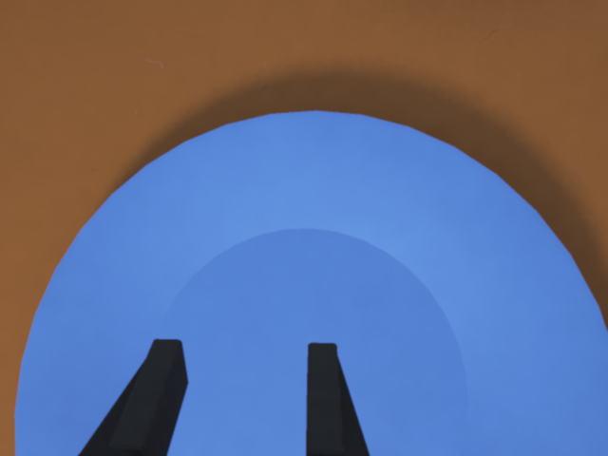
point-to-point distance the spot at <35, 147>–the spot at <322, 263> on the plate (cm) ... 15
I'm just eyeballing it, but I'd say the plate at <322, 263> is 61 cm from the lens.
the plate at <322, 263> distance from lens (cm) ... 18
